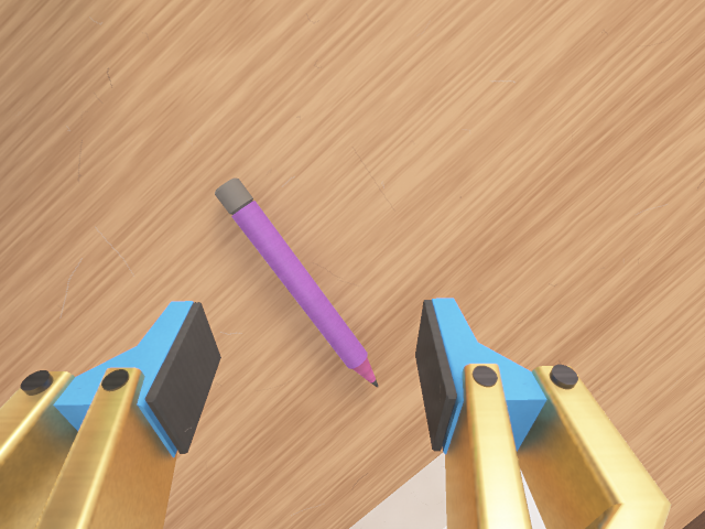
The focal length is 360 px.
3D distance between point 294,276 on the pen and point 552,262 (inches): 4.6
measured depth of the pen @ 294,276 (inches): 5.4
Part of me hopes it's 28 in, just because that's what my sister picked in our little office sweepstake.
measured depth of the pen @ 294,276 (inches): 5.4
